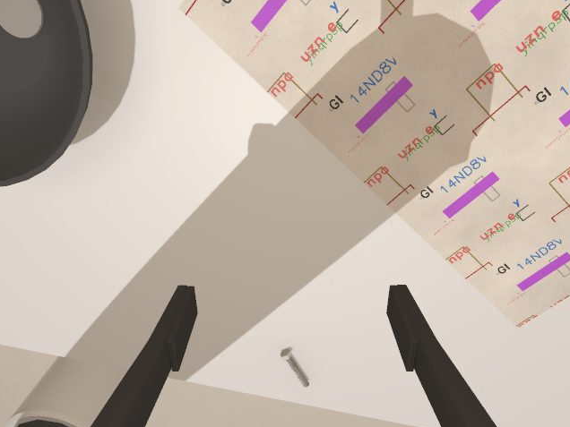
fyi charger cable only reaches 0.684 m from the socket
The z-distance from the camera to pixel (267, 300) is 0.277 m.
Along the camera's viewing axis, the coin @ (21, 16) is 0.201 m out.
